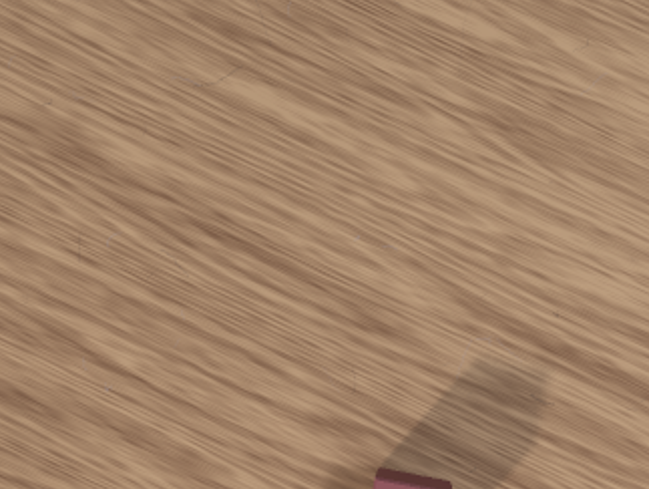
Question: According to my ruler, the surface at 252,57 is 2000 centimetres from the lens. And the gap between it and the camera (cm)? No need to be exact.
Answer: That 2000 centimetres doesn't fit this picture. I'd estimate 37 centimetres.

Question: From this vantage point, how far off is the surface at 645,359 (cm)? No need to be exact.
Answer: Roughly 33 centimetres

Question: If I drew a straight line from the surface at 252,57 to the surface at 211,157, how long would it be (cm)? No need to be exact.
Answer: Roughly 5 centimetres

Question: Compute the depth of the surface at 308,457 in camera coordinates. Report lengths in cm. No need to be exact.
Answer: Roughly 34 centimetres

